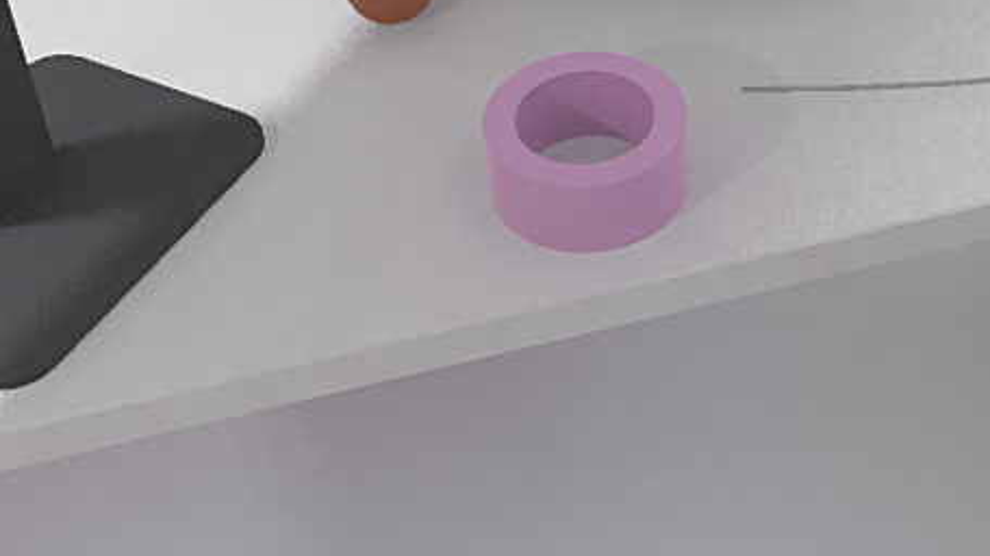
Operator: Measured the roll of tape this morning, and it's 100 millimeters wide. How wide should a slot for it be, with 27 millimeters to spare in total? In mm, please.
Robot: Going by the figure you gave, it's 127 millimeters.
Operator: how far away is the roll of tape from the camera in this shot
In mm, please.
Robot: 991 millimeters.
